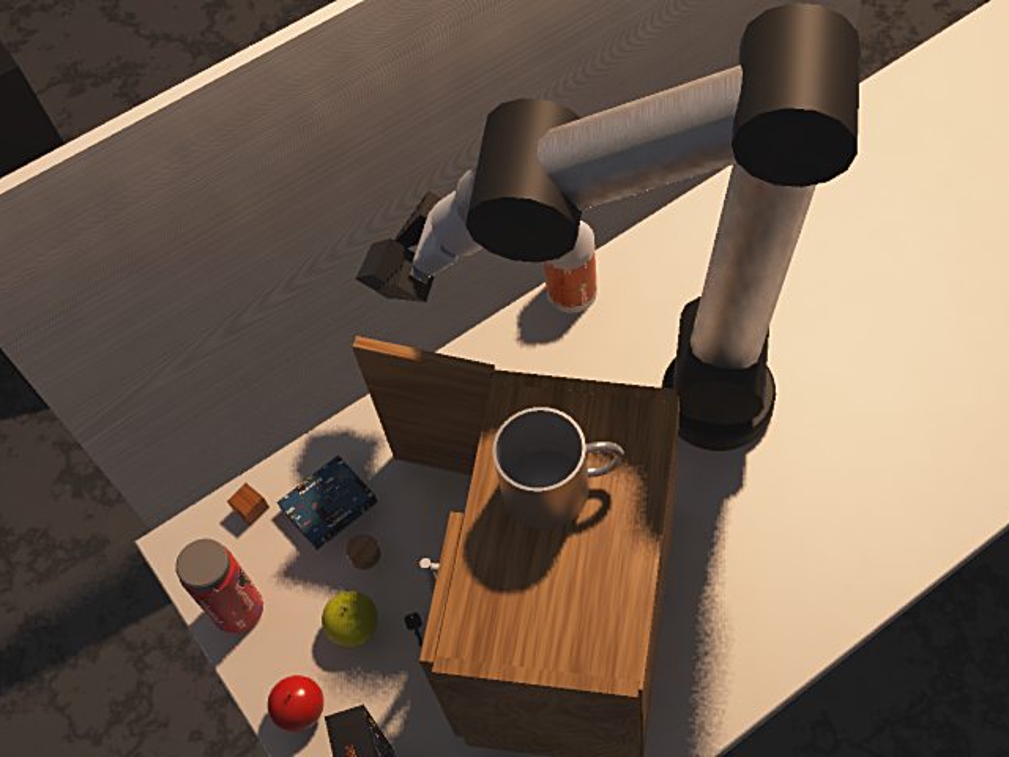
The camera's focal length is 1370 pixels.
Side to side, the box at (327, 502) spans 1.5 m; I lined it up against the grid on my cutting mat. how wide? Roughly 0.09 m. The 1.5 m figure must have the wrong number or unit.
